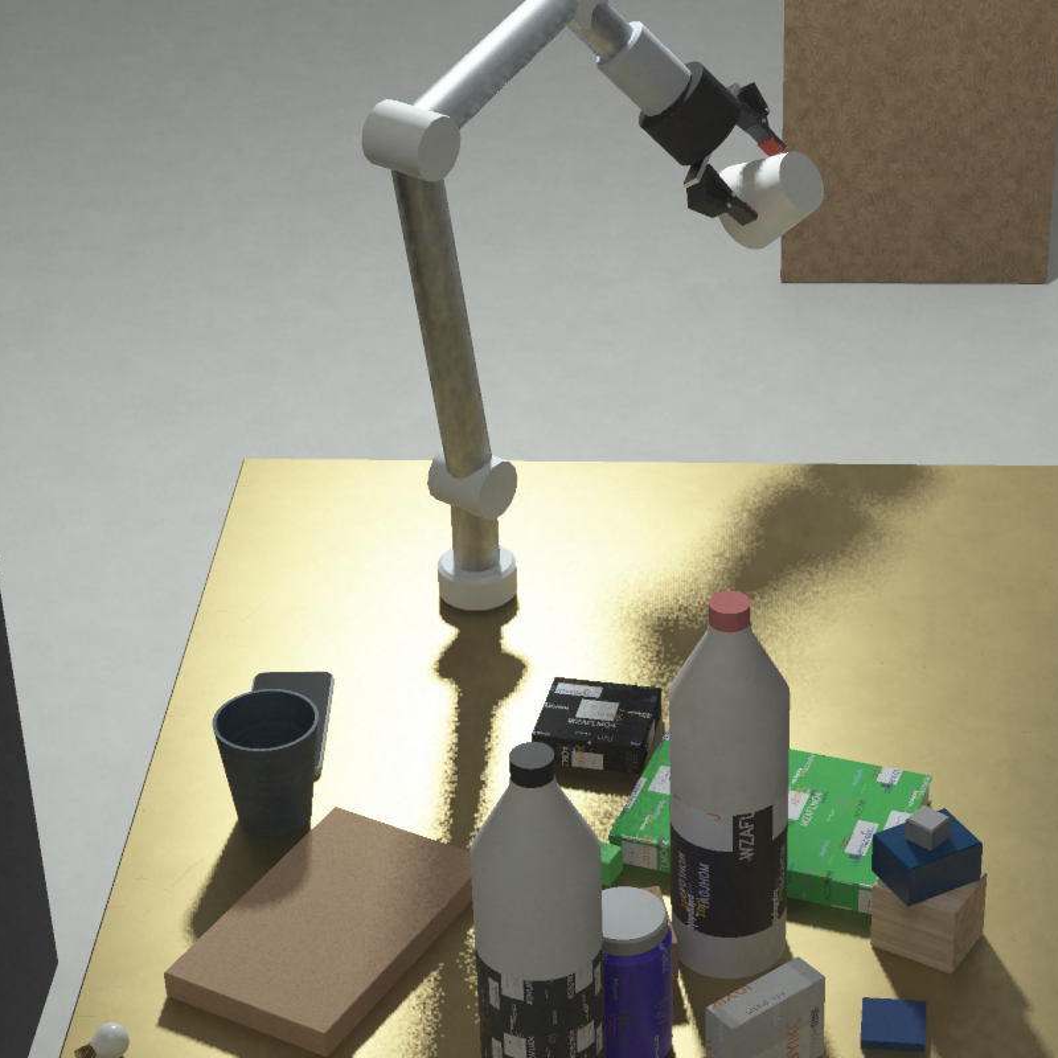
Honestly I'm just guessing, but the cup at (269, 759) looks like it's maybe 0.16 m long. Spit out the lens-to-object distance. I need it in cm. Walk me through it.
Physical size: about 12.1 cm
Opposite edges: (265, 689), (265, 839)
Size in the image = 839 - 689 = 150 px
Focal length: about 2870 px
Distance from the camera = focal length * physical size / size in the image = 2870 * 12.1 / 150 = 231.5 cm
